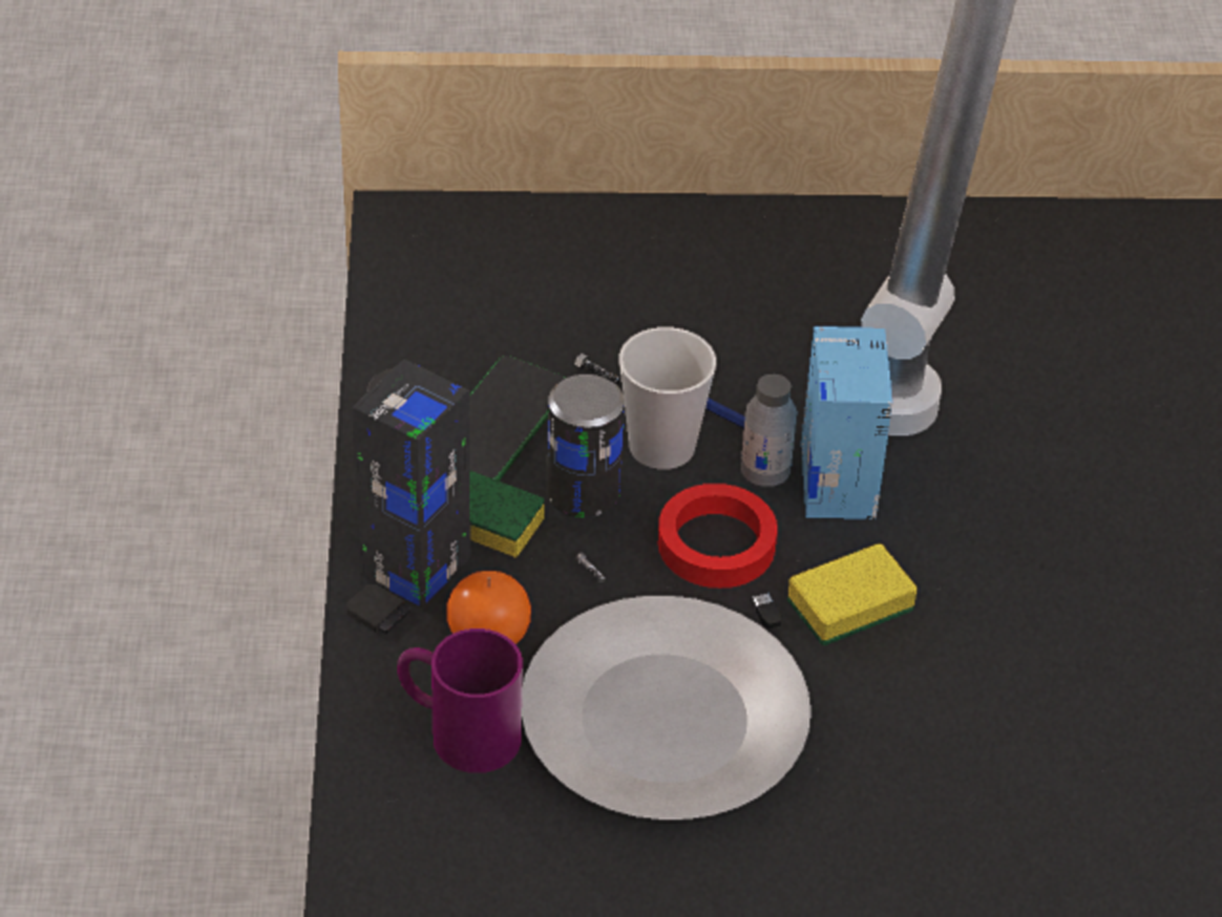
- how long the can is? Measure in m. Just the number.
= 0.13
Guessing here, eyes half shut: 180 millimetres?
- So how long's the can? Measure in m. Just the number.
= 0.13
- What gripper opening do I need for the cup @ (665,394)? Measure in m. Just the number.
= 0.07
